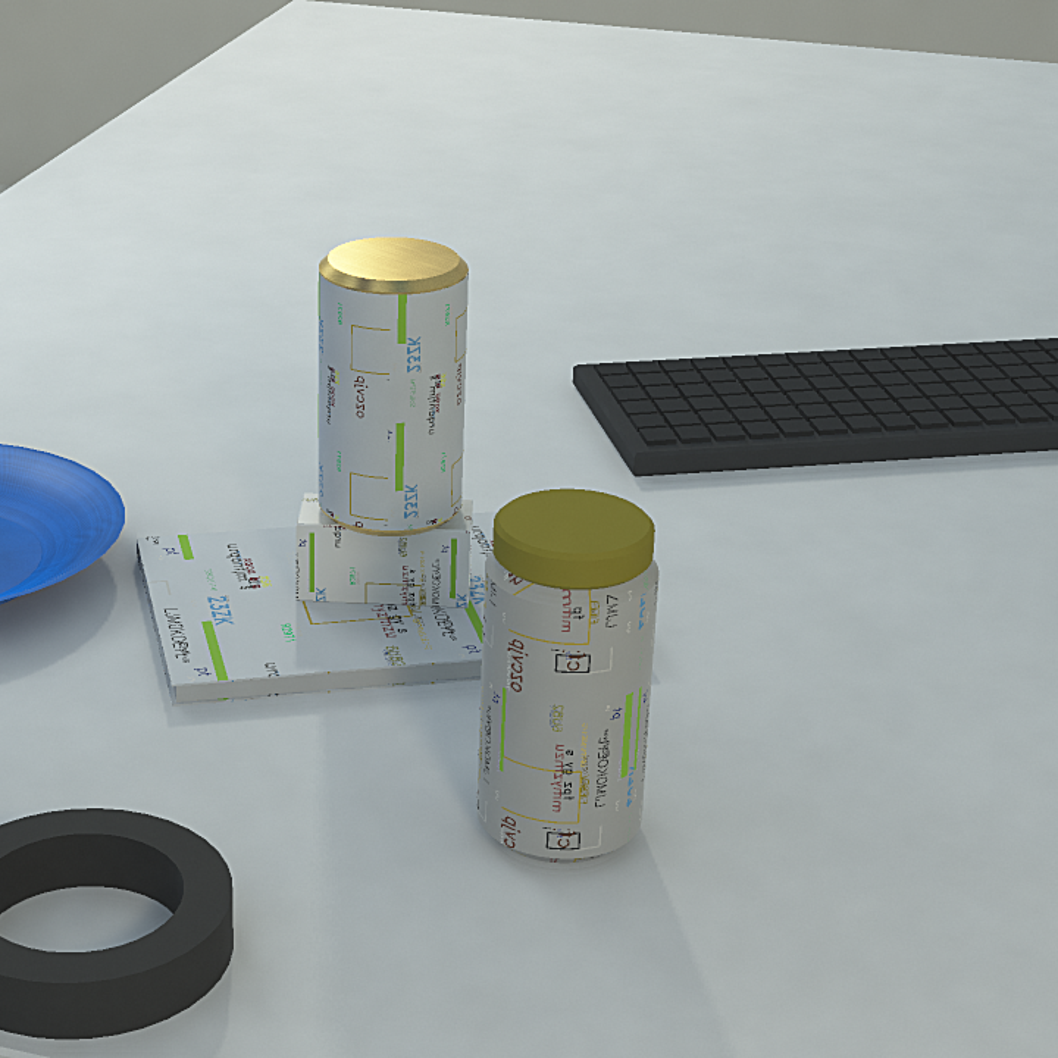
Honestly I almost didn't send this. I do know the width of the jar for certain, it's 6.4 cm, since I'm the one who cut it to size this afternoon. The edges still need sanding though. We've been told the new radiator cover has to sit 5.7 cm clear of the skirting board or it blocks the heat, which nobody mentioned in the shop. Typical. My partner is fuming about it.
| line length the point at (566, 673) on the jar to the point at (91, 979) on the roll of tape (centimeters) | 20.8 |
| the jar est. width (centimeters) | 6.4 |
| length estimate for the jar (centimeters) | 14.4 |
